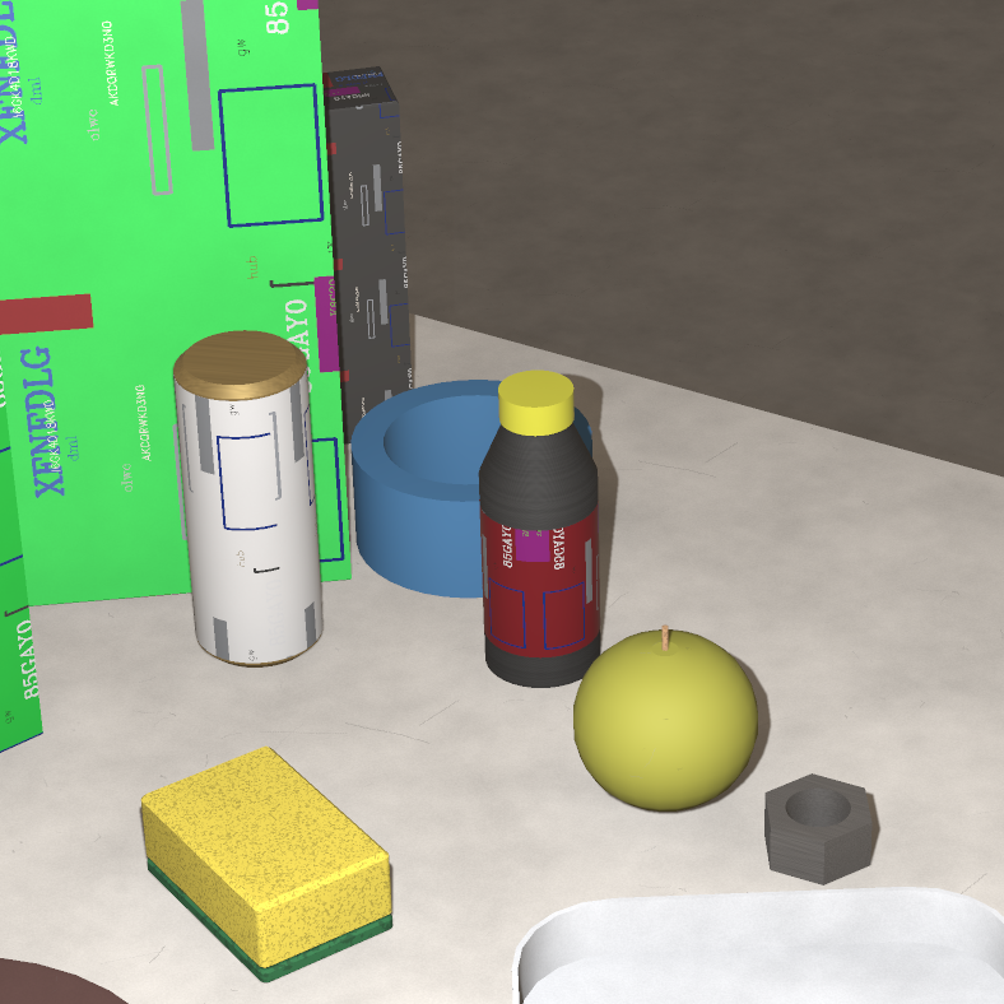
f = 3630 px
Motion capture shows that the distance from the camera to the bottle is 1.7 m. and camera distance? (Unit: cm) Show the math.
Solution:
Distance from the camera ≈ 170.0 cm (your figure)
There's nothing to calculate: the depth is 170.0 cm.
